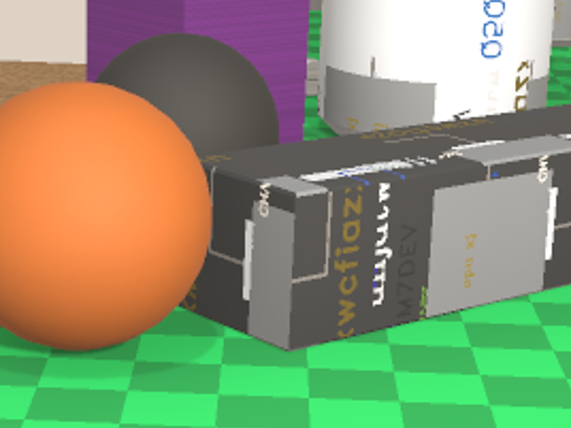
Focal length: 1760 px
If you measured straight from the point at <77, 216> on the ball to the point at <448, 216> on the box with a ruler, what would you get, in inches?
4.1
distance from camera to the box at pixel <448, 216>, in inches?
17.1
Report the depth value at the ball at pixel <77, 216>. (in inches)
14.6
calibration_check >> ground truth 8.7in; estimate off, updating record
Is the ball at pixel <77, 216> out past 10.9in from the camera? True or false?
false
